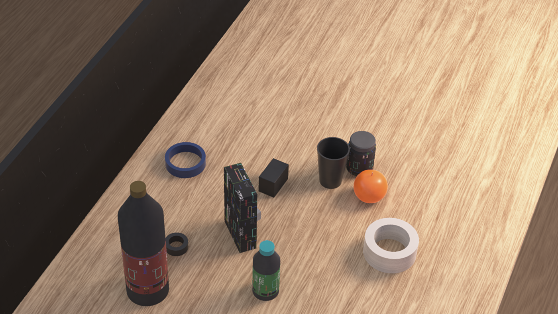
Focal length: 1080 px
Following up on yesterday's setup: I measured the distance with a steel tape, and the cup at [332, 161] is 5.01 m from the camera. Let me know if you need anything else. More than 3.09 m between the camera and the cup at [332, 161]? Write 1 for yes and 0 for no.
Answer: 1
